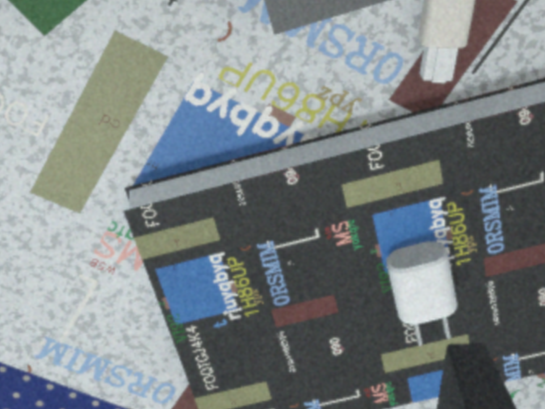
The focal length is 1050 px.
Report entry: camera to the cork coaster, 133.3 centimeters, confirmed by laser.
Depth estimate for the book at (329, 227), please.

Around 44.8 centimeters.

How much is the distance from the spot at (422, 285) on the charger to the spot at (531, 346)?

Around 8.1 centimeters.

